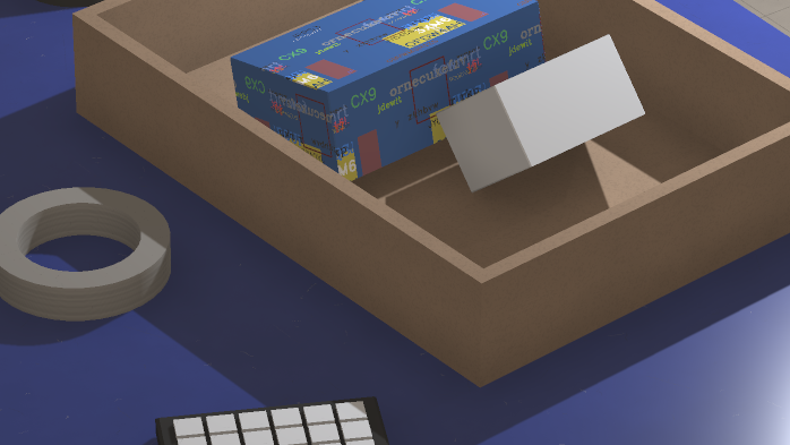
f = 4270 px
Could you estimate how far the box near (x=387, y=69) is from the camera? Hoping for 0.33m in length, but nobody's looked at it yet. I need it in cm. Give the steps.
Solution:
True size ≈ 19.0 cm
Edges: (270, 127), (539, 14)
Apparent size = √((539 − 270)² + (127 − 14)²) = 292 px
Distance from the camera = focal length × true size / apparent size = 4270 × 19.0 / 292 = 277.8 cm
